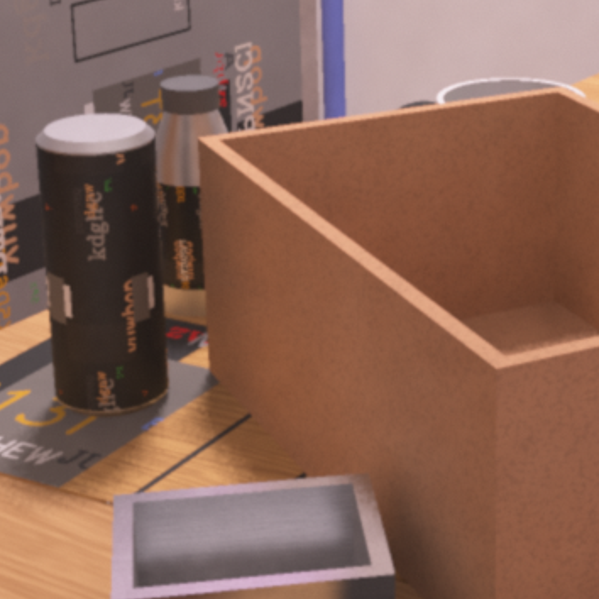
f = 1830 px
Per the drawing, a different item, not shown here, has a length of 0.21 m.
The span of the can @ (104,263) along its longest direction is 0.139 m.
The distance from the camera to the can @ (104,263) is 0.824 m.
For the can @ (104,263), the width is 0.051 m.
